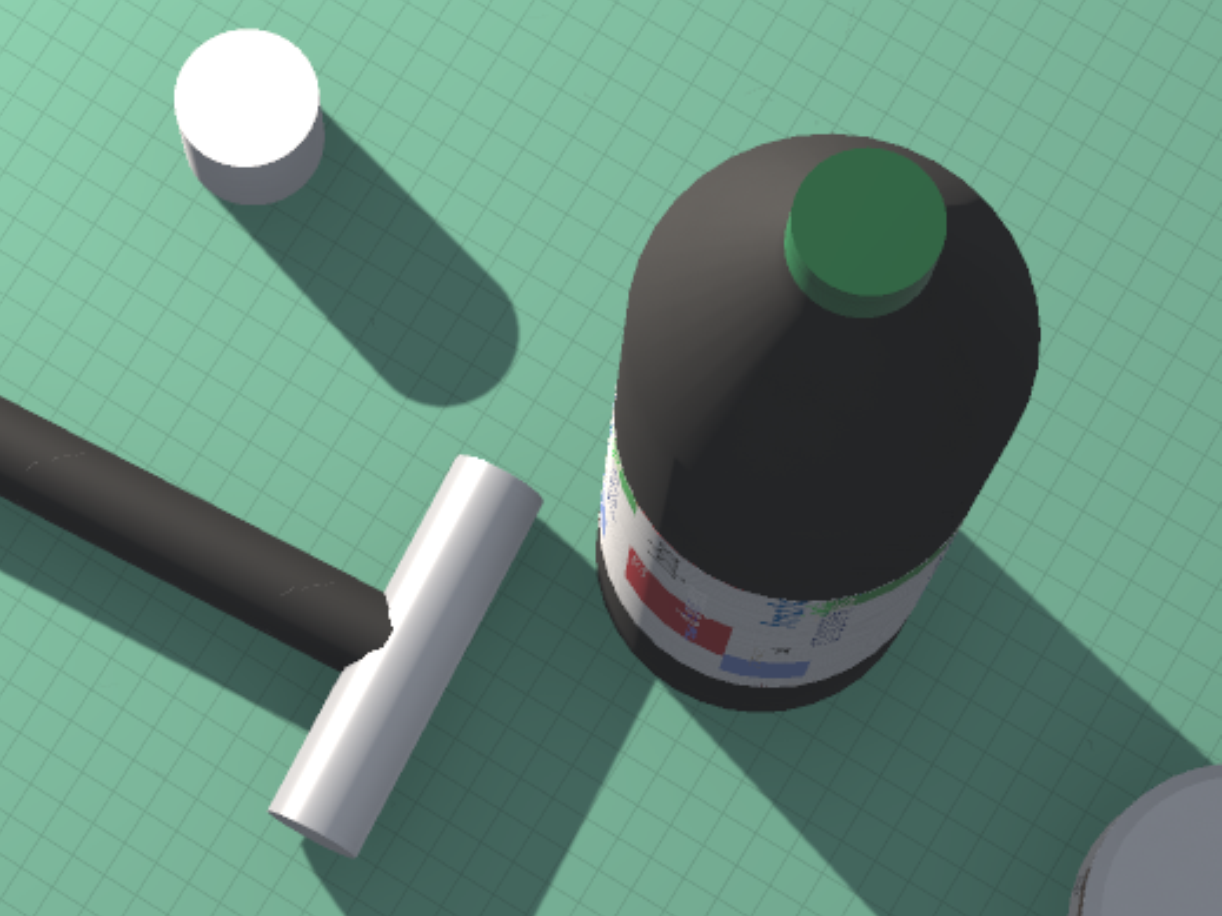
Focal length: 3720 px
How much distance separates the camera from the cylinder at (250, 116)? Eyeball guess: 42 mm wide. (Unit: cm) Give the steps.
Physical size ~ 3.9 cm
Edges: (180, 128), (319, 105)
Size in the image = sqrt((319 - 180)**2 + (128 - 105)**2) = 141 px
Distance = focal length * physical size / size in the image = 3720 * 3.9 / 141 = 102.9 cm
